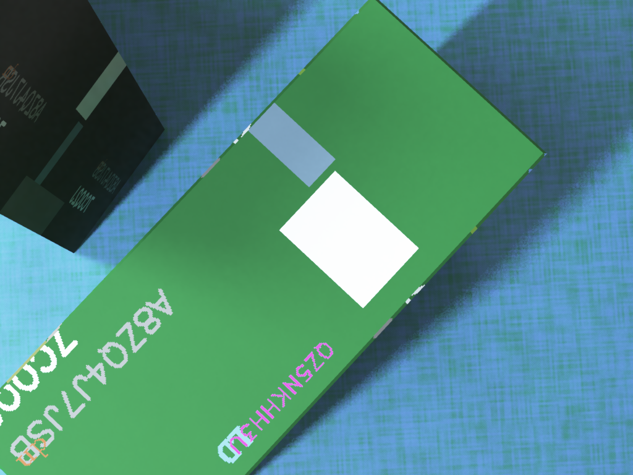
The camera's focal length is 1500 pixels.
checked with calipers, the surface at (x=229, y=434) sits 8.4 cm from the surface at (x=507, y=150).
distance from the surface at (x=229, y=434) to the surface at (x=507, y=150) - 8.4 cm.
